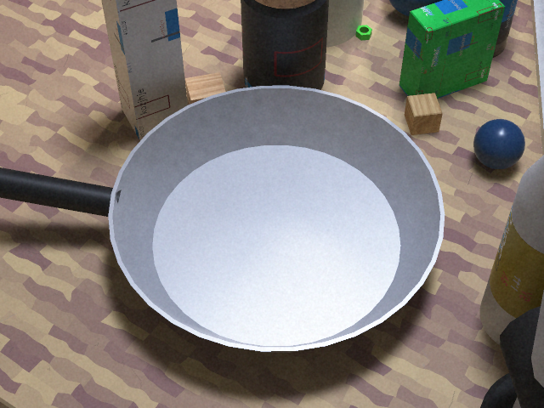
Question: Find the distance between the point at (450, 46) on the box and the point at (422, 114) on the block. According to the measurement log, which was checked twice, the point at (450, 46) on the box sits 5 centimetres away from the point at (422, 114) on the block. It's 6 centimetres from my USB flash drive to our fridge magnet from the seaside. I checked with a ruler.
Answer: 5 centimetres.

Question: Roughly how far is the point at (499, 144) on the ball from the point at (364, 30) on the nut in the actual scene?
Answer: 16 centimetres.

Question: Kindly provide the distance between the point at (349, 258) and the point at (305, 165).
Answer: 8 centimetres.

